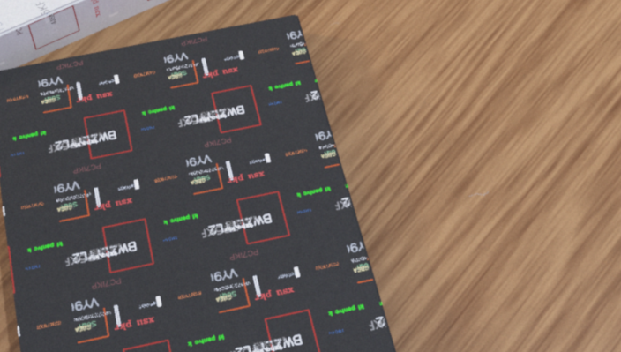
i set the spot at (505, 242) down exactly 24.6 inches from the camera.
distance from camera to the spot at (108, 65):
26.2 inches.
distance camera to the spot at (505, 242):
24.6 inches.
